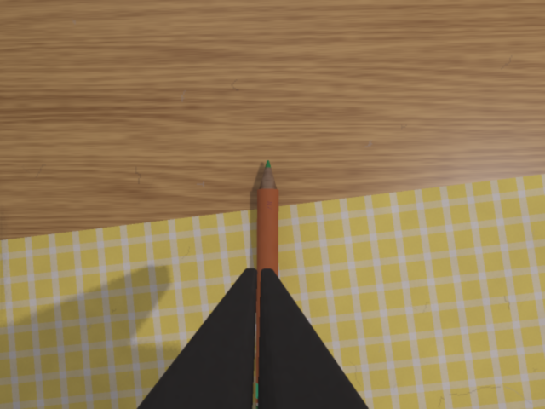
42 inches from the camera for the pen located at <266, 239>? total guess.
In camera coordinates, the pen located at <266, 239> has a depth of 8.1 inches.
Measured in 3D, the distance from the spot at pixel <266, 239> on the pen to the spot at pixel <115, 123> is 3.8 inches.
